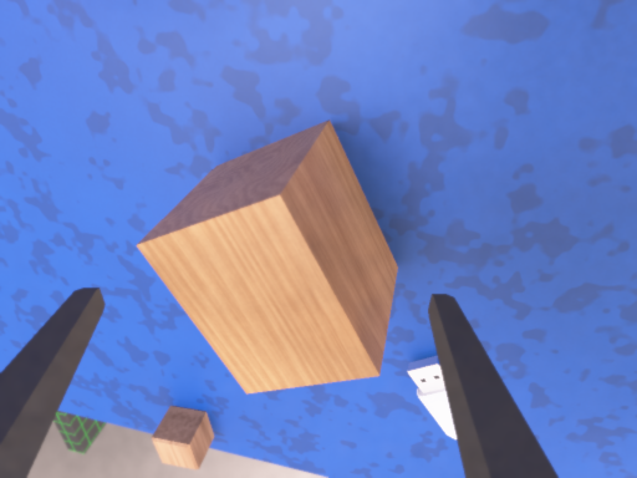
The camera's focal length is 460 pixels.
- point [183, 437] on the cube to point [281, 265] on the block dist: 14.7 cm
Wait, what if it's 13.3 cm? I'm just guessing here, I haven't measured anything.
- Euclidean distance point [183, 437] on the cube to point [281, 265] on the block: 14.7 cm
